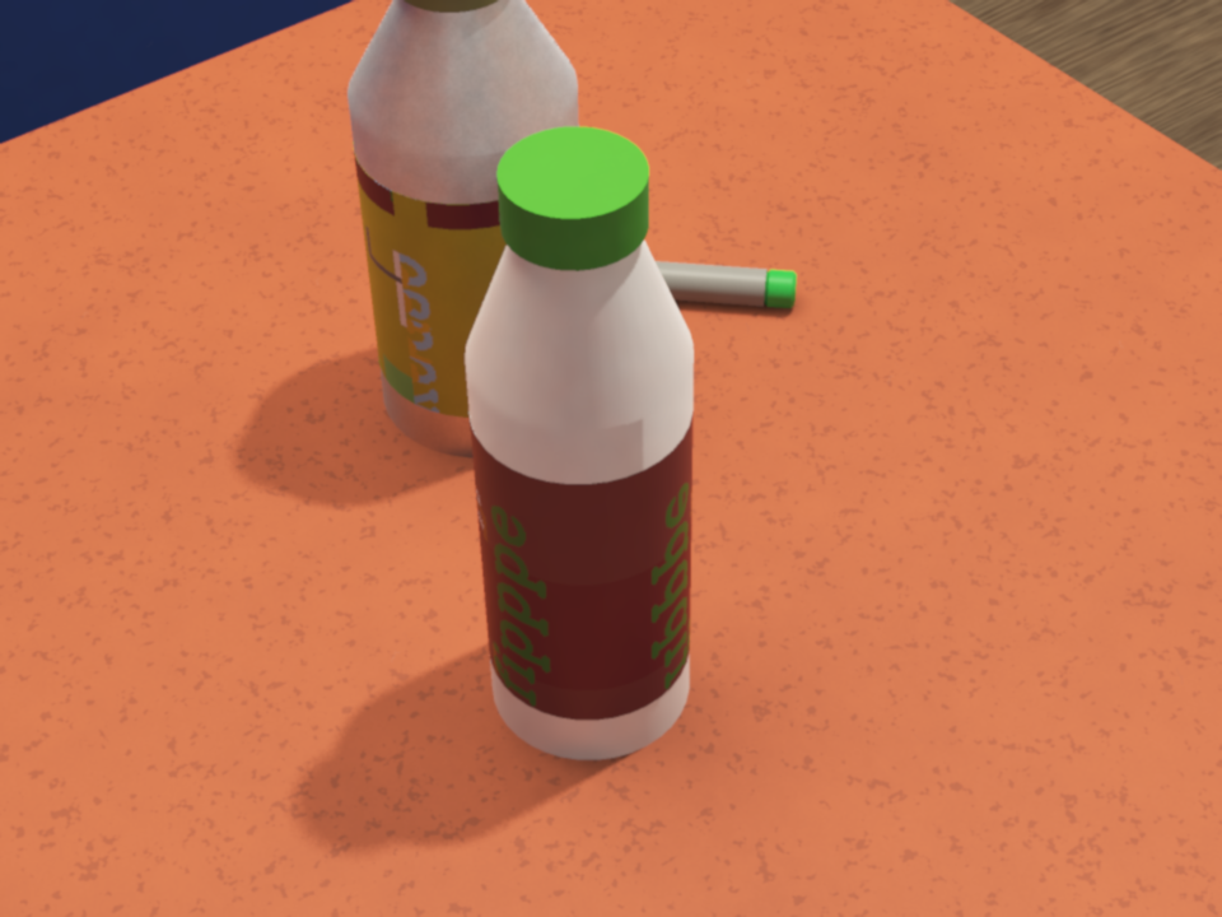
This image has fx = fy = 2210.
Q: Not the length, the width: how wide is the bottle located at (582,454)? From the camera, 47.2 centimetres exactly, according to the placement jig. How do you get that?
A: Depth ≈ 47.2 cm (your figure)
Edges: (472, 443), (691, 443)
Apparent size = 691 - 472 = 219 px
Physical size = depth · apparent size / focal length = 47.2 · 219 / 2210 = 4.7 cm
